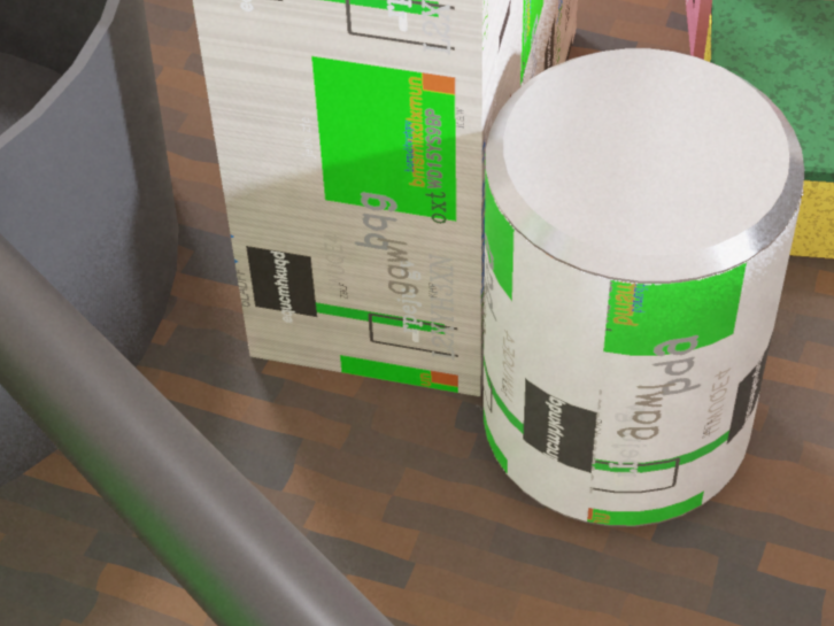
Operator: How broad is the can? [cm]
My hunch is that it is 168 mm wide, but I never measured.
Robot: 7 centimeters
